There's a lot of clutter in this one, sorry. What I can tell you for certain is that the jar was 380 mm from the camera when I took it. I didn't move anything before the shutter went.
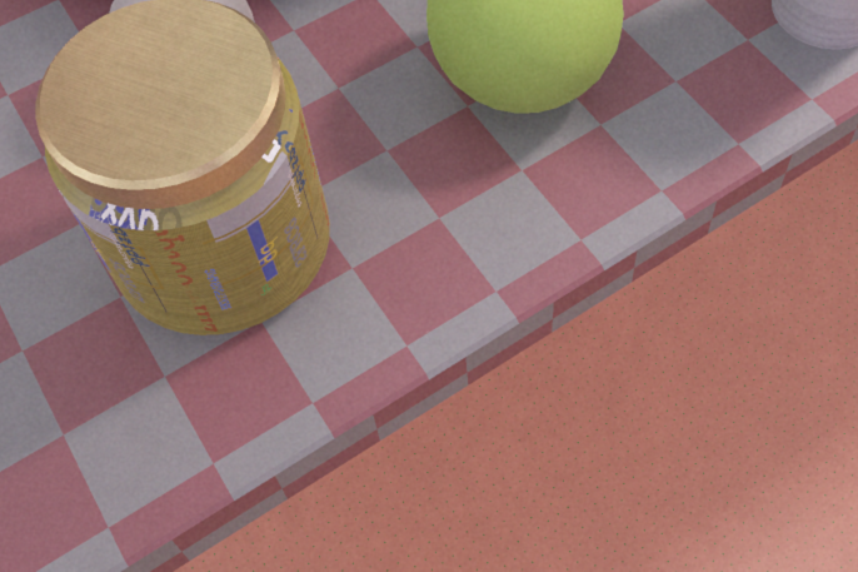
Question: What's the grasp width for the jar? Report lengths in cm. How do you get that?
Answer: Depth = 38.0 cm (given)
Edges: (82, 229), (298, 100)
Span in pixels = √((298 - 82)² + (229 - 100)²) = 252 px
Focal length ≈ 1130 px
True span = depth · span in pixels / focal length = 38.0 · 252 / 1130 = 8.5 cm
